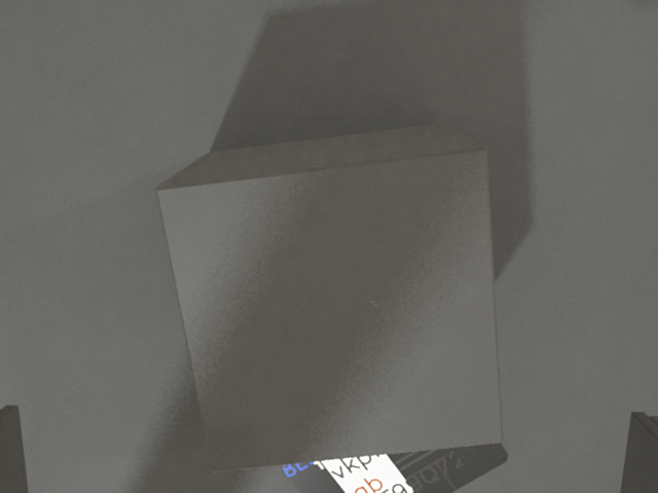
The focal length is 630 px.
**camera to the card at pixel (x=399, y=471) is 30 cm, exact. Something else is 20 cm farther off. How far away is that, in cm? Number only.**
50

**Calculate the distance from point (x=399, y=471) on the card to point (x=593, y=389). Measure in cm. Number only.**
9.8

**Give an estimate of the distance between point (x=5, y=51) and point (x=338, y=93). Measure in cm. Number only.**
13.4

